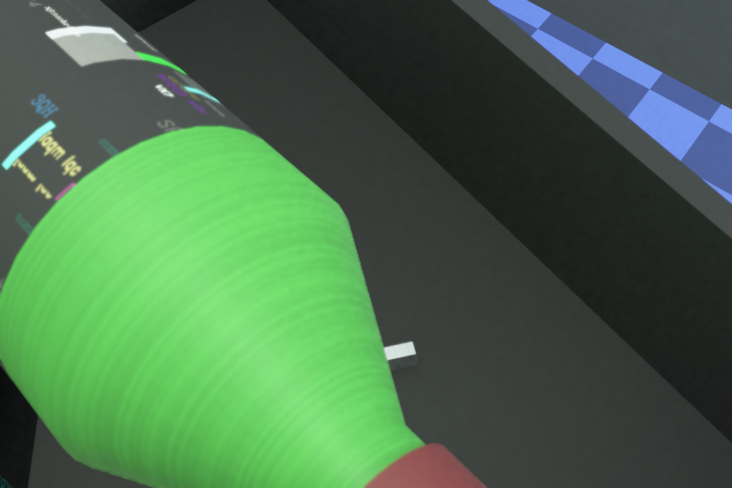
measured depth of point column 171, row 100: 188 millimeters
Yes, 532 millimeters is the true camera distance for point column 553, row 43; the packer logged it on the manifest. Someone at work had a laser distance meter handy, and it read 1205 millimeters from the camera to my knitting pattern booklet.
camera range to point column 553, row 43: 532 millimeters
